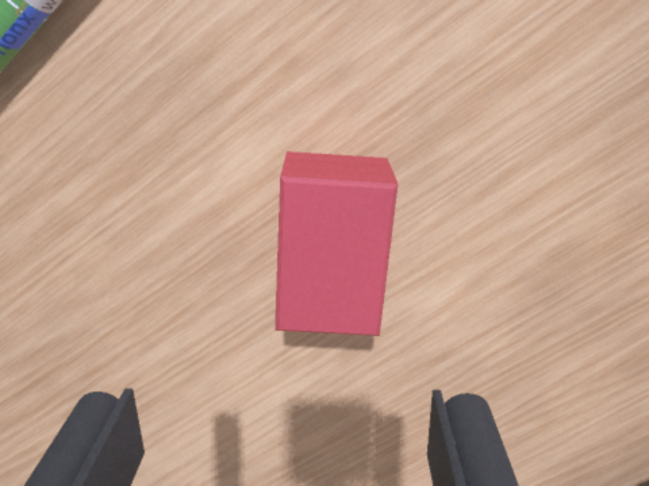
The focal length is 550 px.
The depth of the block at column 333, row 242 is 17cm.
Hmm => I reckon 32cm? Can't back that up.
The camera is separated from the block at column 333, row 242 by 17cm.
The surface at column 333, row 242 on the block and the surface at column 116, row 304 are 9.9cm apart.
